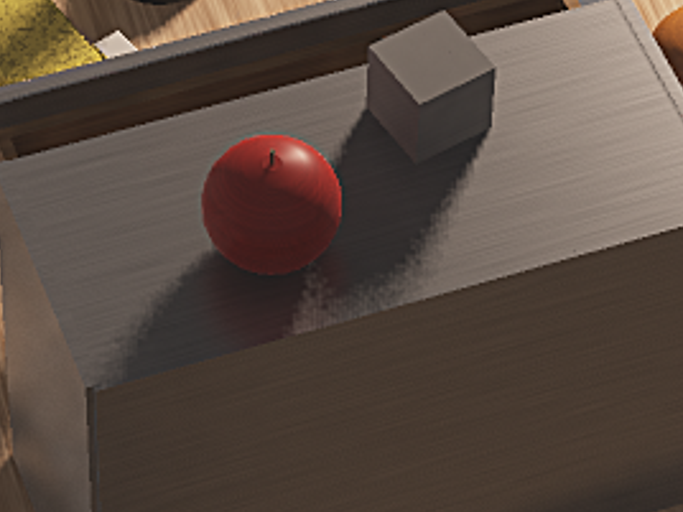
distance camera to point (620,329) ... 2.26 metres
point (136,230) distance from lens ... 2.19 metres
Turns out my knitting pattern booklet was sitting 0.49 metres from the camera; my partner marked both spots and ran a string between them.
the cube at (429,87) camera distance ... 2.2 metres
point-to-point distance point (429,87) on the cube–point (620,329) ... 0.19 metres
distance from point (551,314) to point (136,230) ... 0.24 metres
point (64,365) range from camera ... 2.17 metres
